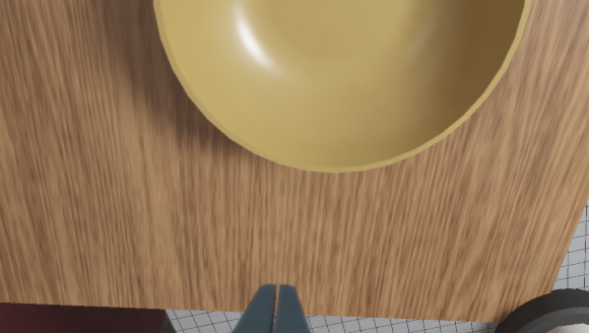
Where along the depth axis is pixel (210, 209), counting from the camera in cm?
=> 33.5
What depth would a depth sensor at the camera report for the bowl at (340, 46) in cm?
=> 28.5
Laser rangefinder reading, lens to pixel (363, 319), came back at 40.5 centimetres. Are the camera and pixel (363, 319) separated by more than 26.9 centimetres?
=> Yes
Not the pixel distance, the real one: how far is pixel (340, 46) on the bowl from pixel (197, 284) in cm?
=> 19.9
